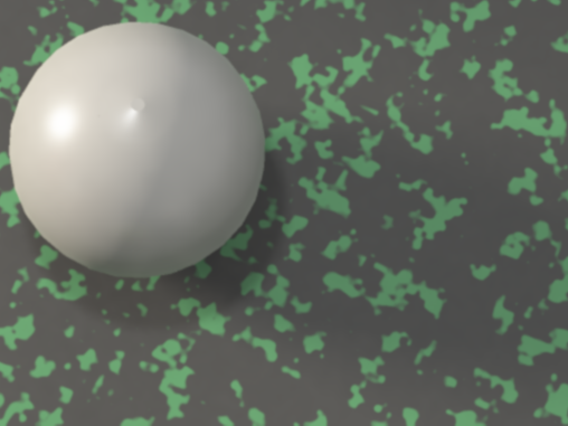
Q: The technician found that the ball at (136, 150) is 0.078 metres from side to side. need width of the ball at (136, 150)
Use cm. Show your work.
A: True size = 7.8 cm (your figure)
No estimate is needed, so the answer is 7.8 cm.
